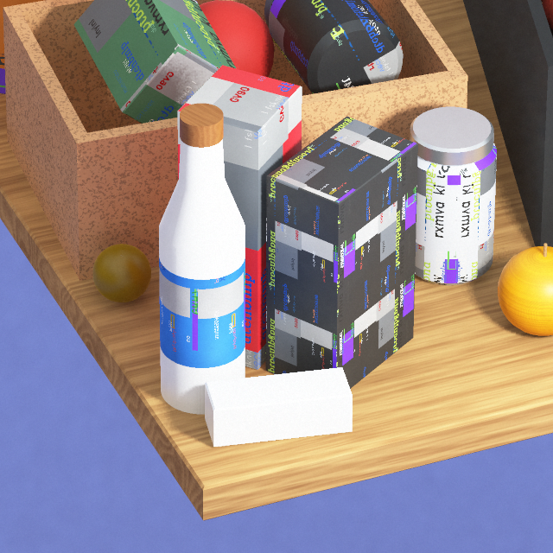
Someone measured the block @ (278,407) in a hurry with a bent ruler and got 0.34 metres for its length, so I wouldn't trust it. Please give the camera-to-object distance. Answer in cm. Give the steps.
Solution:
True size ≈ 10.3 cm
Edge pixels: (205, 415), (352, 398)
Size in pixels = √((352 - 205)² + (415 - 398)²) = 148 px
Focal length ≈ 4650 px
Distance from the camera = focal length × true size / size in pixels = 4650 × 10.3 / 148 = 323.6 cm
